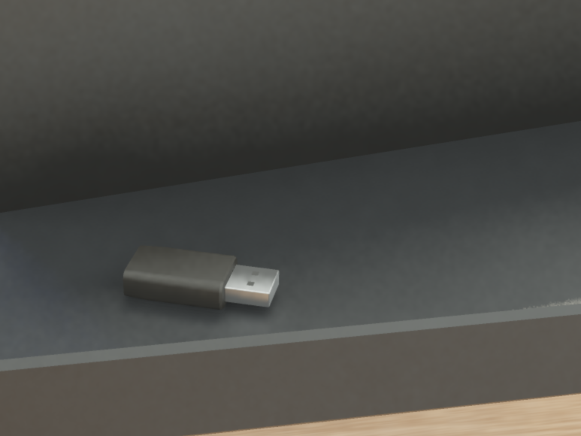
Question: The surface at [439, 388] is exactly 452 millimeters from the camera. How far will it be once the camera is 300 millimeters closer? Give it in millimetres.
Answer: 152

